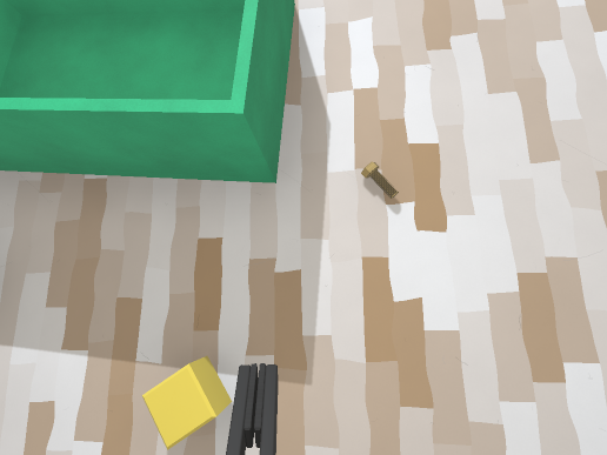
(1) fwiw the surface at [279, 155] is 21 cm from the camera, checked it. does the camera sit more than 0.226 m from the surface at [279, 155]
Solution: no
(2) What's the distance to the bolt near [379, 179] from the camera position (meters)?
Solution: about 0.194 m
